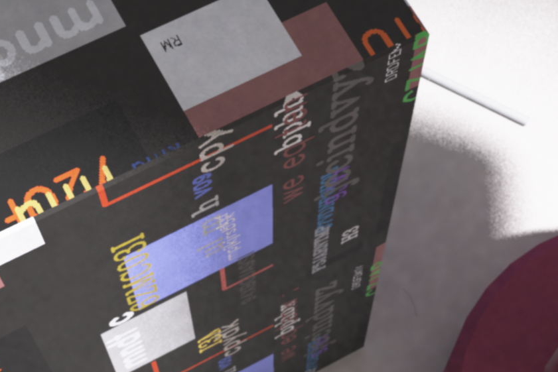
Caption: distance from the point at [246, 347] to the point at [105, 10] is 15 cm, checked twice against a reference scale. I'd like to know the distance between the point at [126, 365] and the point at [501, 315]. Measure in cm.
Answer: Approximately 14.2 cm.
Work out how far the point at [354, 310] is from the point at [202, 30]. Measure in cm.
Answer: Approximately 17 cm.
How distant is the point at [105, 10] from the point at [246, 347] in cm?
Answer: 15 cm.
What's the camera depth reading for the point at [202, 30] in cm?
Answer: Approximately 26.2 cm.
